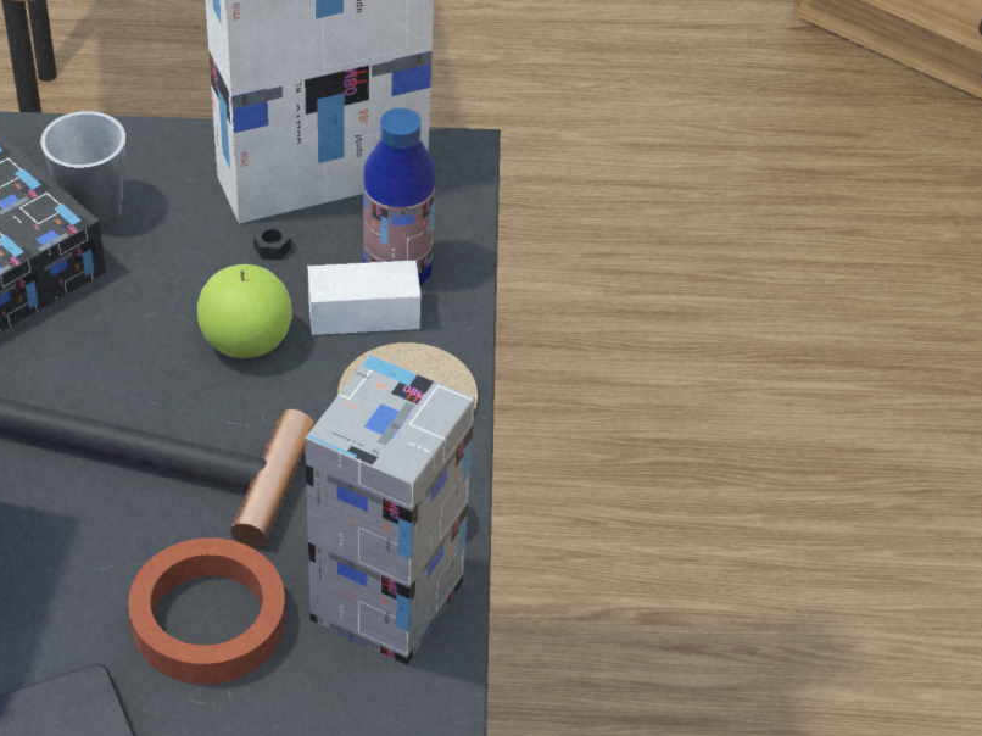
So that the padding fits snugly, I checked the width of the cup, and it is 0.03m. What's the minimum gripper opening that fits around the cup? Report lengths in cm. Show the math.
Physical size ~ 3.0 cm (given)
There's nothing to calculate: the width is 3.0 cm.
